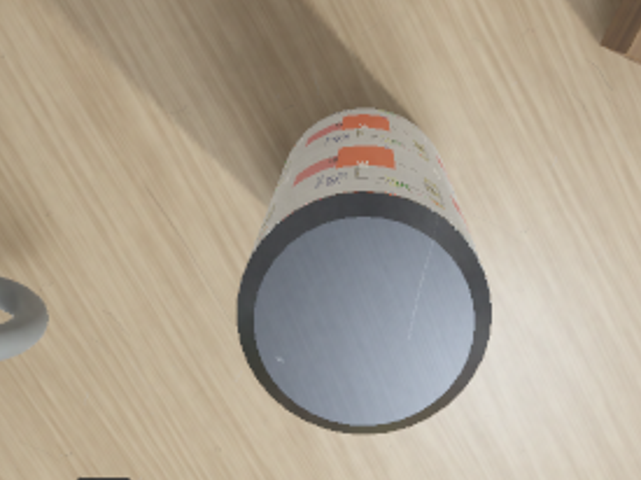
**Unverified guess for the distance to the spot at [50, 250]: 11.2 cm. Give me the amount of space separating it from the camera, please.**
35.4 cm

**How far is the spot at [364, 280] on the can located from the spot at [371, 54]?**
13.8 cm

